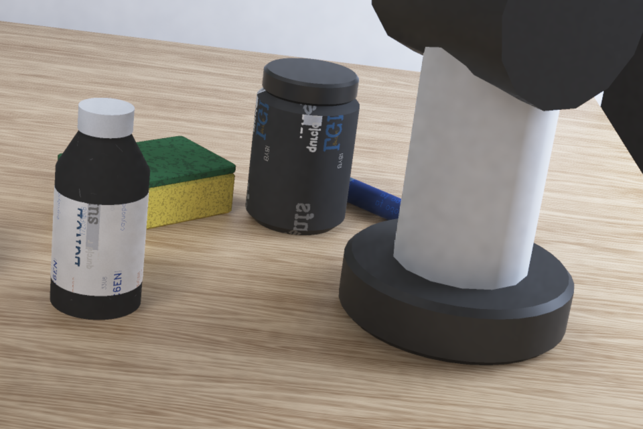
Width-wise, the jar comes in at 7 centimetres.
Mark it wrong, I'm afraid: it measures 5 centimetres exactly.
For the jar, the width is 5 centimetres.
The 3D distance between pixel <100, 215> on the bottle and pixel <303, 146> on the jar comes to 13 centimetres.
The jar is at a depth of 61 centimetres.
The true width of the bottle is 4 centimetres.
